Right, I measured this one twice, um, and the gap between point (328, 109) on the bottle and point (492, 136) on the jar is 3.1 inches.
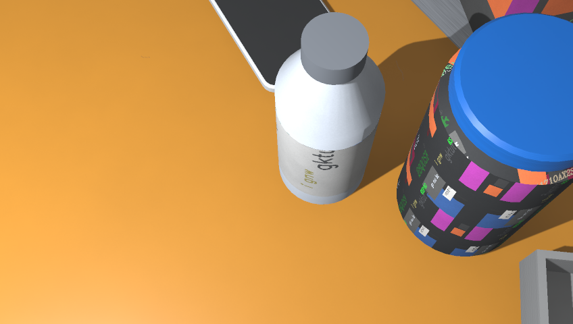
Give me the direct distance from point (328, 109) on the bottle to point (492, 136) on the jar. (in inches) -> 3.1 inches
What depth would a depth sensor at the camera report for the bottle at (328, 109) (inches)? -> Approximately 11.8 inches
